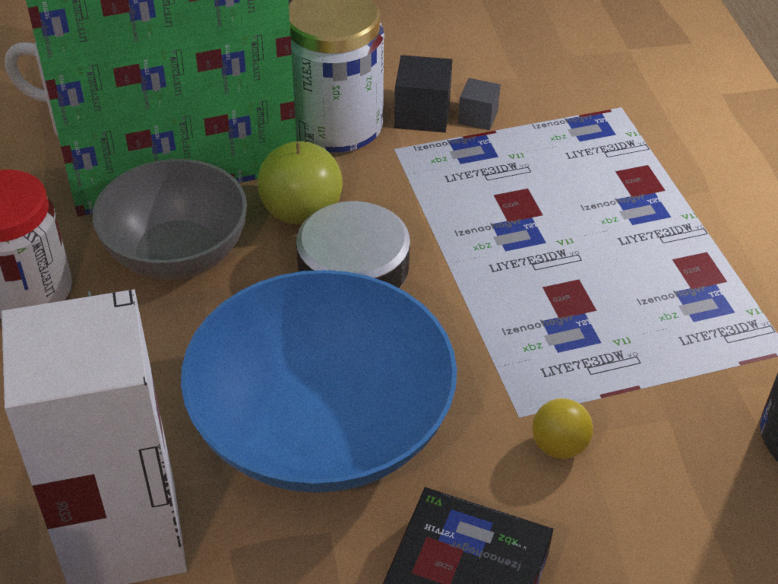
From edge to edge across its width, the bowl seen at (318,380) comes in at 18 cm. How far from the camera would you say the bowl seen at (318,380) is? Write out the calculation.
Physical size ≈ 18.0 cm (as stated)
Edge pixels: (181, 381), (456, 381)
Apparent size = 456 − 181 = 275 px
Focal length ≈ 1210 px
Distance from the camera = focal length × physical size ÷ apparent size = 1210 × 18.0 ÷ 275 = 79.2 cm
